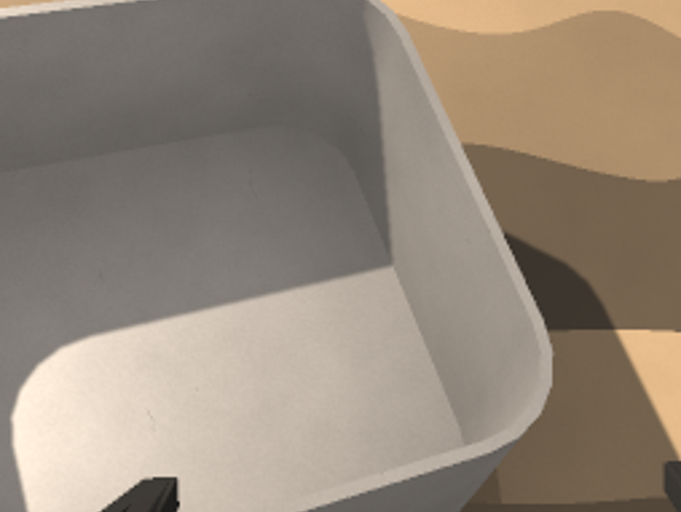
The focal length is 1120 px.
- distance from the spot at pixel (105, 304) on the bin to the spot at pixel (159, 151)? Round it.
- 4 centimetres.
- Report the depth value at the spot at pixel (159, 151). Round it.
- 28 centimetres.
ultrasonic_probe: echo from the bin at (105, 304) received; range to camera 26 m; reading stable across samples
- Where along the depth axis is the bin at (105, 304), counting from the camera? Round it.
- It looks closer to 26 centimetres, so I'd double-check that 26 m.
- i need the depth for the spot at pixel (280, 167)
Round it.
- 28 centimetres.
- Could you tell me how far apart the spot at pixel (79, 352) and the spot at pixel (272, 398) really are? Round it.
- 4 centimetres.
